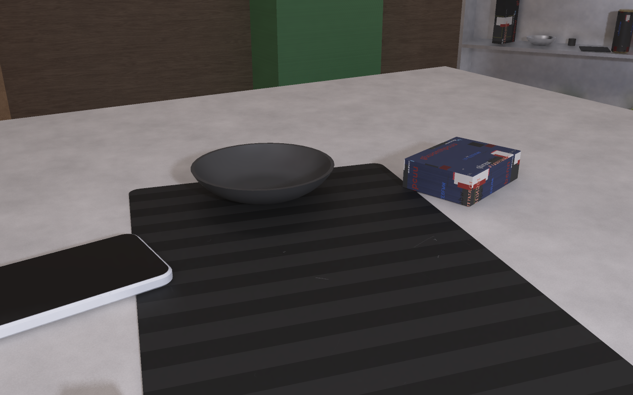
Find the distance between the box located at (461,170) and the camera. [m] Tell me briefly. Roughly 0.503 m from the viewpoint.
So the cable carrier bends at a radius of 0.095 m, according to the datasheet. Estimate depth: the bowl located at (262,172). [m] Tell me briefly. I'd say 0.566 m.
